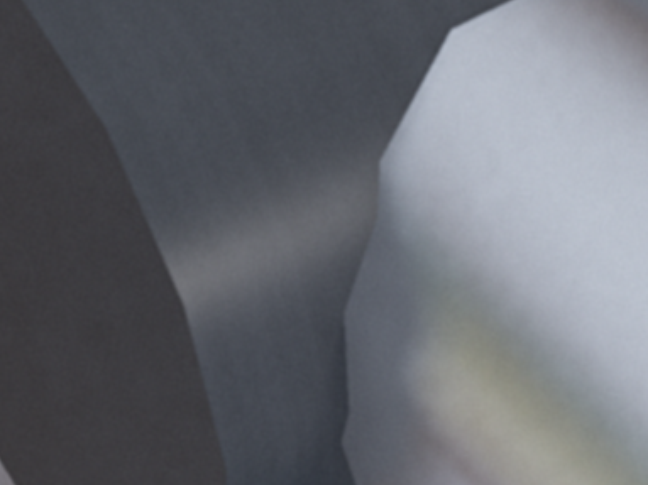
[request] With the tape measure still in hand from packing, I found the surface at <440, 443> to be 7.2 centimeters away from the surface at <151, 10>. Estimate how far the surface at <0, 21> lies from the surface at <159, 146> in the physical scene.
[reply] It comes to 3.4 centimeters.
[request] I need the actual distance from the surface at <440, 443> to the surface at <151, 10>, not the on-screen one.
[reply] It's 7.2 centimeters.
